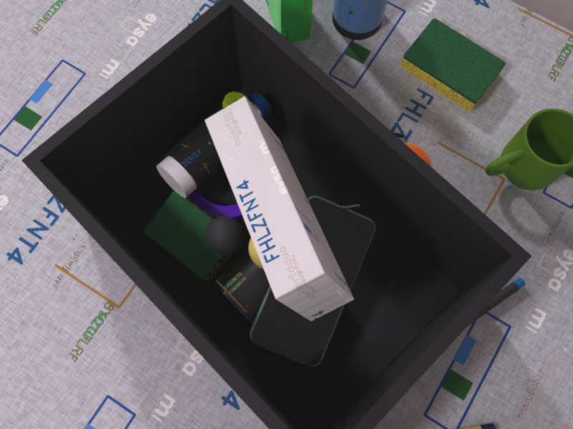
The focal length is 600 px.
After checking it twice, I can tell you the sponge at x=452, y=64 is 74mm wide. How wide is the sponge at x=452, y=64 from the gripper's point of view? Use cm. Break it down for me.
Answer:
Actual size = 7.4 cm, as given
No estimate is needed, so the answer is 7.4 cm.
